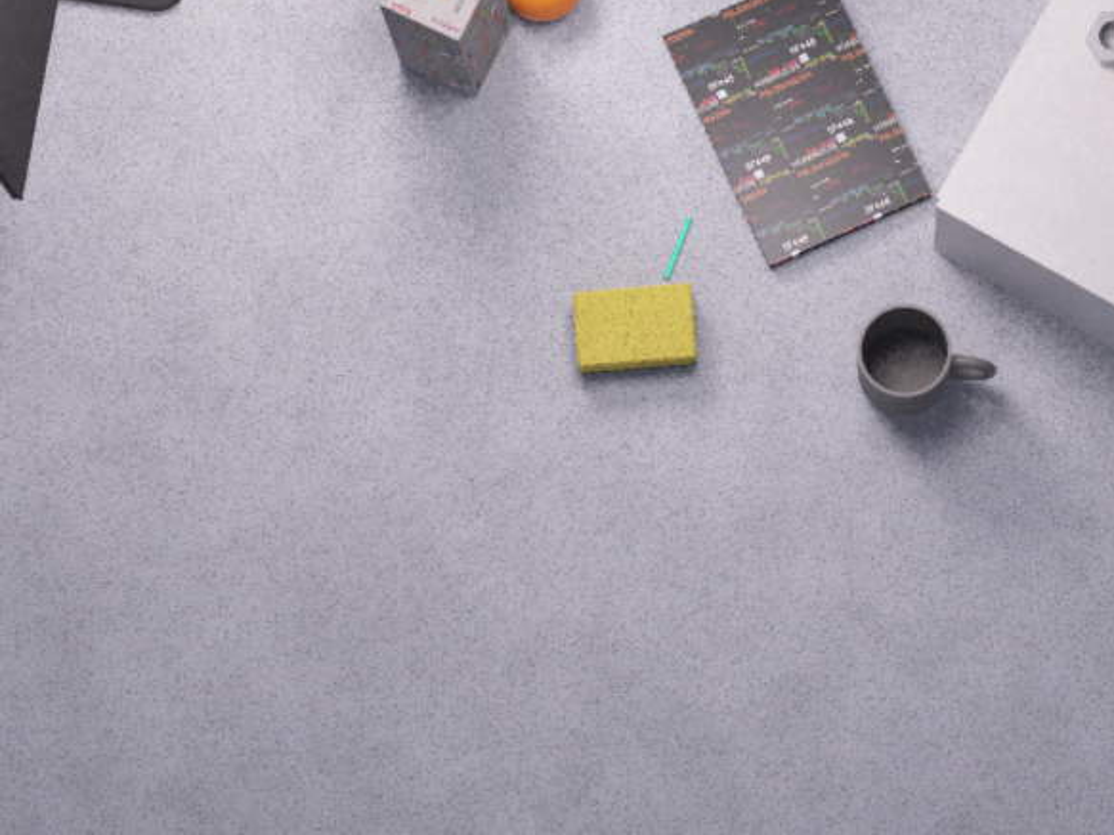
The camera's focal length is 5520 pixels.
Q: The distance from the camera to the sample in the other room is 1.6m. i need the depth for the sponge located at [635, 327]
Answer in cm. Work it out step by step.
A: True size: about 9.6 cm
Endpoints: (575, 333), (695, 323)
Apparent size = sqrt((695 - 575)^2 + (333 - 323)^2) = 120 px
Distance = focal length * true size / apparent size = 5520 * 9.6 / 120 = 441.6 cm
